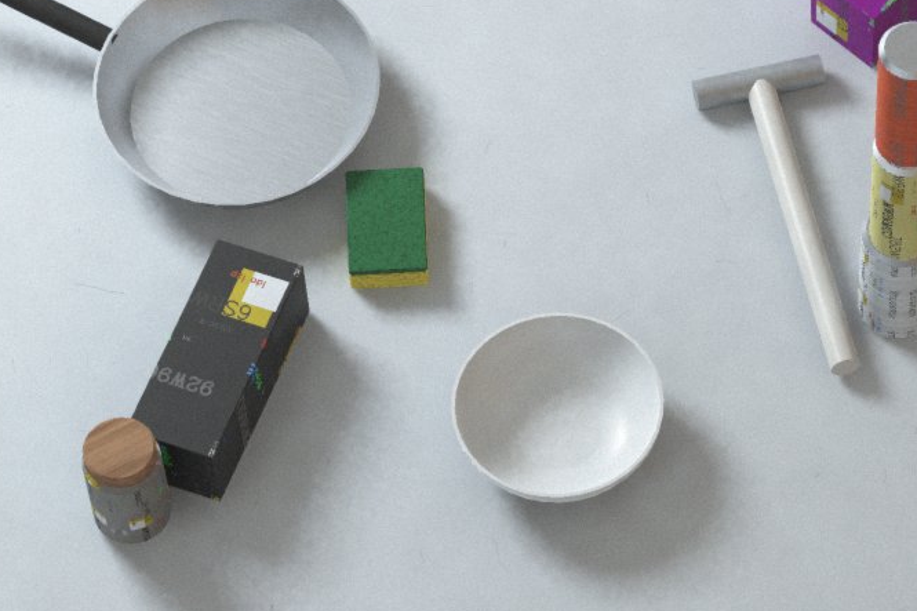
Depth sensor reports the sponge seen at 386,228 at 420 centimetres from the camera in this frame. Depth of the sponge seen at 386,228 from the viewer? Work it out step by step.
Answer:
Depth ≈ 420.0 cm, as given
There's nothing to calculate: the depth is 420.0 cm.
